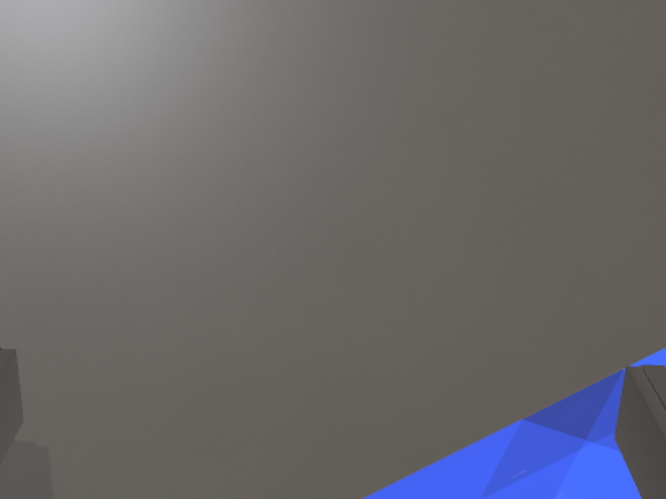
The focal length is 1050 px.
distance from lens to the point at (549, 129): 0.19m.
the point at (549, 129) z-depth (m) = 0.19
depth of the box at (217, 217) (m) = 0.176
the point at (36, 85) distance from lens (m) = 0.161
